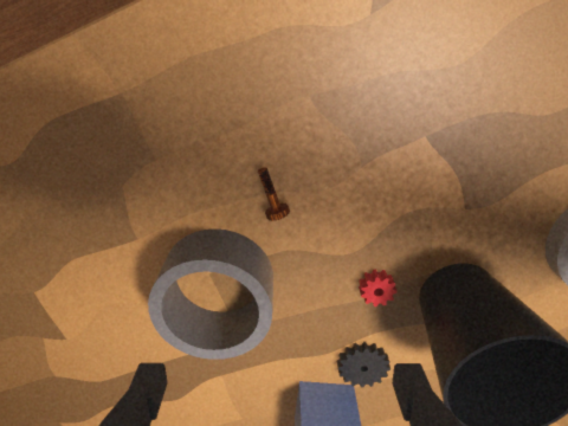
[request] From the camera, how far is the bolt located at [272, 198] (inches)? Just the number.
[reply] 12.4
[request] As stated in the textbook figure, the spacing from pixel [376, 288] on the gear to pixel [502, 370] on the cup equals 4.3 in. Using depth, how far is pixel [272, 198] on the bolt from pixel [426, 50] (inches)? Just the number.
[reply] 5.6
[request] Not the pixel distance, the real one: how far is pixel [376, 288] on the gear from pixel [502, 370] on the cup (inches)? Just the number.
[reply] 4.3
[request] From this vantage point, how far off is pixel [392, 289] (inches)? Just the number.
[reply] 13.4
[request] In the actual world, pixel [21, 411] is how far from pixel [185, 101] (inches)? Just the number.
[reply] 14.9
